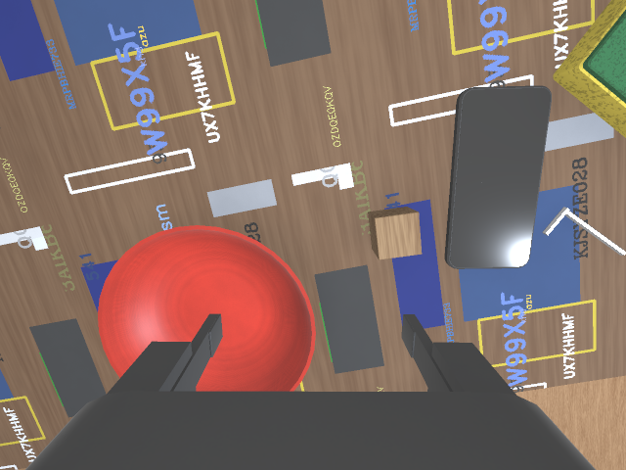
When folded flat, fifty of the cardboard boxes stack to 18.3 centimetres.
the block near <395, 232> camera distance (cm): 23
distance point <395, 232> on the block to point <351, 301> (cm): 8.2
